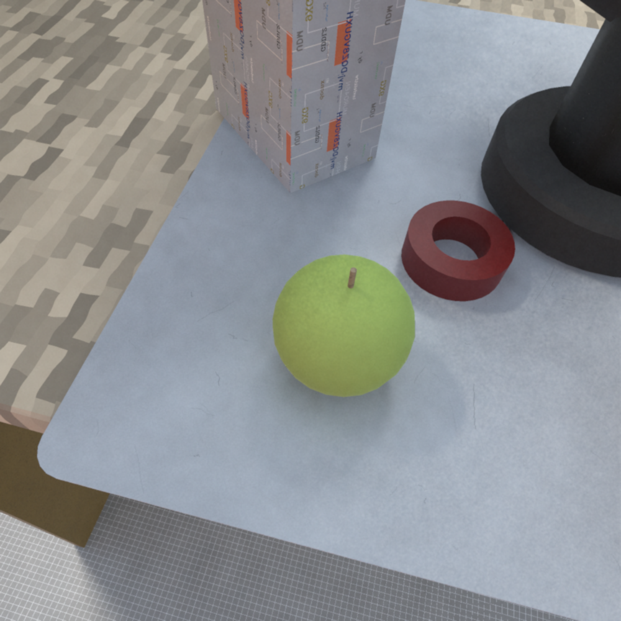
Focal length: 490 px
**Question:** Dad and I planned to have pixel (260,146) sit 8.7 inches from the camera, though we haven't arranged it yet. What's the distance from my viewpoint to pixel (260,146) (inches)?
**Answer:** 12.2 inches

